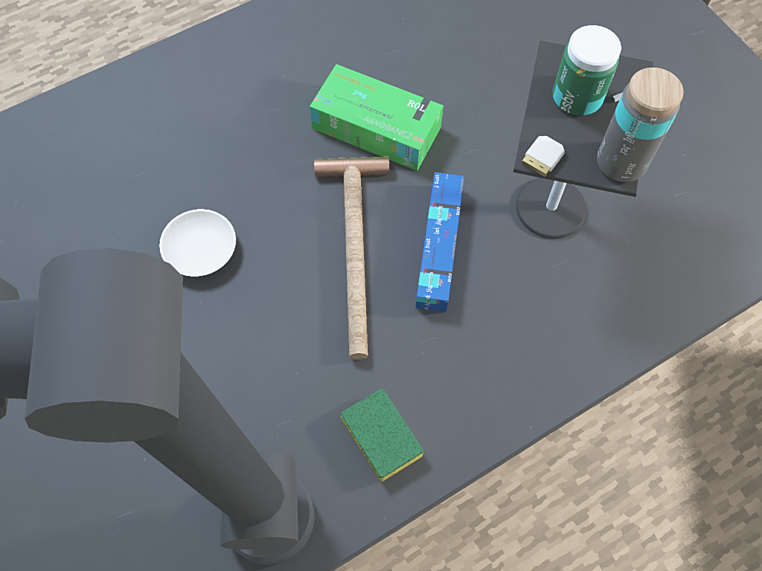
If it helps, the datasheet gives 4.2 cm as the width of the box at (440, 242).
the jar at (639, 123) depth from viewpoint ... 88.4 cm
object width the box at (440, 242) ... 4.2 cm
